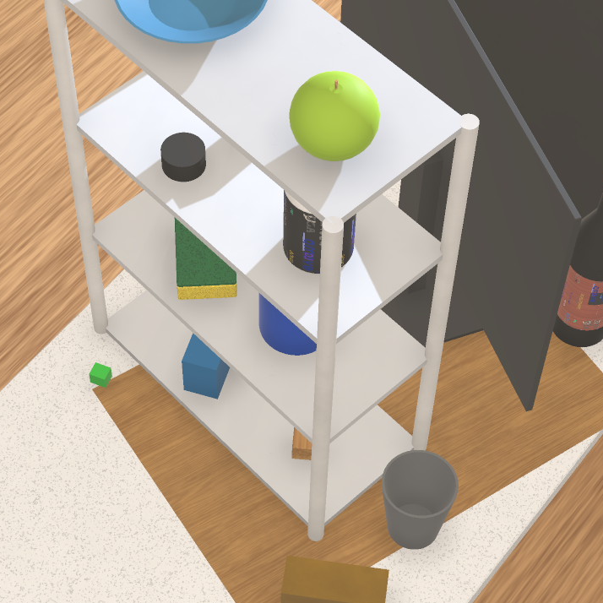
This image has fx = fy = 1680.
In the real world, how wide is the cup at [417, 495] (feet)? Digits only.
0.3
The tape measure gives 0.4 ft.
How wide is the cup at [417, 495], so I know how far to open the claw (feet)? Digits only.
0.4
